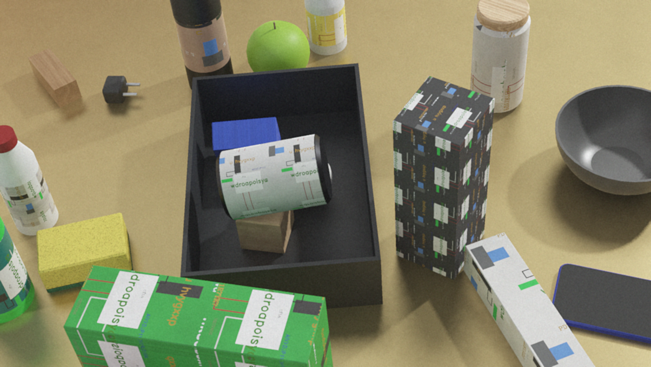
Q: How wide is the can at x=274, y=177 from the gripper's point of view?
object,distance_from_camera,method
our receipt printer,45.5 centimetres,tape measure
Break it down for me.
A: Distance from the camera ≈ 100.9 cm
Edges: (267, 142), (279, 212)
Size in pixels = sqrt((279 - 267)^2 + (212 - 142)^2) = 71 px
Focal length ≈ 970 px
True size = distance from the camera * size in pixels / focal length = 100.9 * 71 / 970 = 7.4 cm
